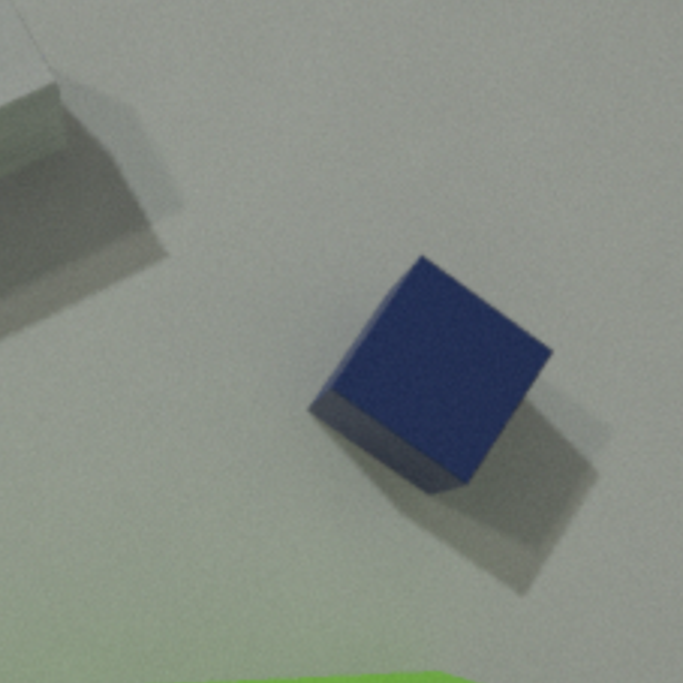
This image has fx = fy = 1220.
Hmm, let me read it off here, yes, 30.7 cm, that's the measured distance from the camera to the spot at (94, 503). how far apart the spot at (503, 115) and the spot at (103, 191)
The Euclidean distance from the spot at (503, 115) to the spot at (103, 191) measures 11 cm.
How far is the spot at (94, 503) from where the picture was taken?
The distance between the lens and the spot at (94, 503) is 30.7 cm.
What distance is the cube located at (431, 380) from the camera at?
The cube located at (431, 380) is at a depth of 28.7 cm.
